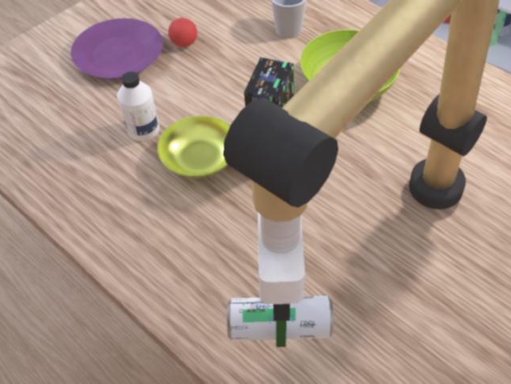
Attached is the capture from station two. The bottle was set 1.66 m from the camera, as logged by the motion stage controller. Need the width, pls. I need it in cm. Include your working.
Depth ~ 166.0 cm, as given
Edges: (121, 110), (152, 101)
Apparent size = sqrt((152 - 121)**2 + (110 - 101)**2) = 32 px
Focal length ~ 660 px
Physical size = depth * apparent size / focal length = 166.0 * 32 / 660 = 8.0 cm
